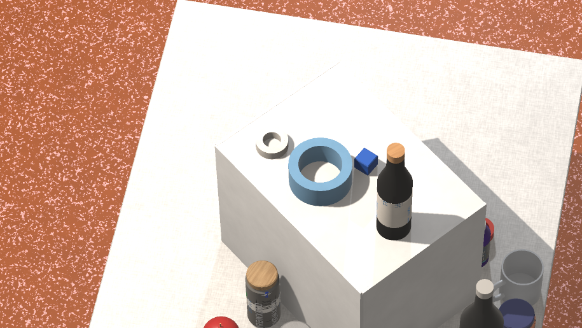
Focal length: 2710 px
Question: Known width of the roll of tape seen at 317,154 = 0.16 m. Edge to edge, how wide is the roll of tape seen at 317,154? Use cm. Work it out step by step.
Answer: True size: about 16.0 cm (as stated)
So the width is 16.0 cm.
